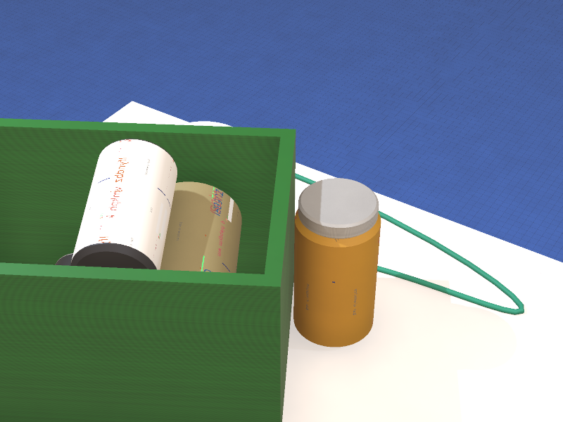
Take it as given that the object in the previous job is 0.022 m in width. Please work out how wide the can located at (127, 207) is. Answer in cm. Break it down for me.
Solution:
Distance from the camera: about 80.2 cm
Edges: (87, 199), (170, 214)
Apparent size = sqrt((170 - 87)^2 + (214 - 199)^2) = 84 px
Focal length: about 1030 px
Physical size = distance from the camera * apparent size / focal length = 80.2 * 84 / 1030 = 6.5 cm
